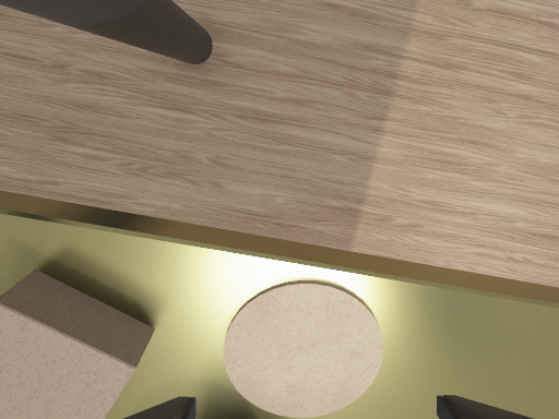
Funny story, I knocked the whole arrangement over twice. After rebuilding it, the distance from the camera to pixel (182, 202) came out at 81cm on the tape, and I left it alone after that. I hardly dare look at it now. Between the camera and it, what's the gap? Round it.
81cm

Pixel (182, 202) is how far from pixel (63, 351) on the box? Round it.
around 68cm

